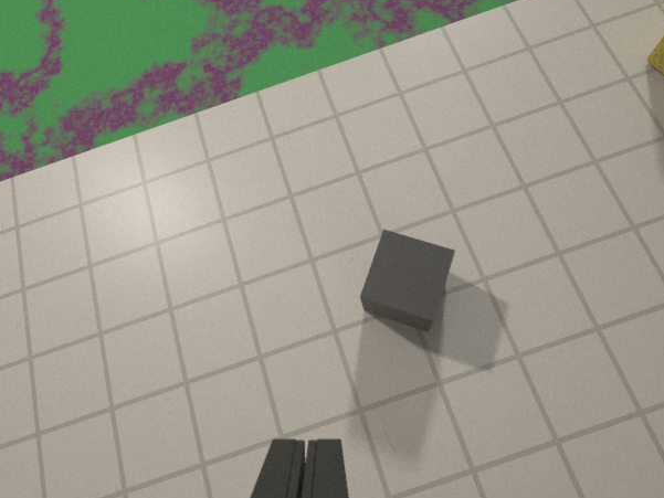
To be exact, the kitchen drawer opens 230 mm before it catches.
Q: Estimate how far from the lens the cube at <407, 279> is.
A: 191 mm or so.
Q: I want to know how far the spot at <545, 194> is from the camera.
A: Estimated at 227 mm.
